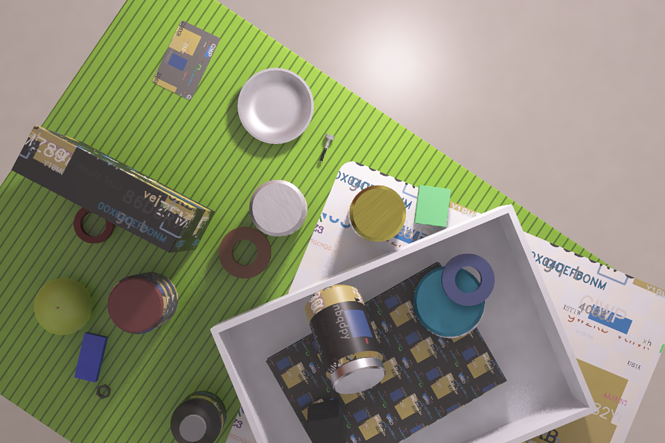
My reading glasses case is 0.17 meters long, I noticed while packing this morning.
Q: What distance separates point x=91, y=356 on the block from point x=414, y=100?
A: ~0.88 meters.
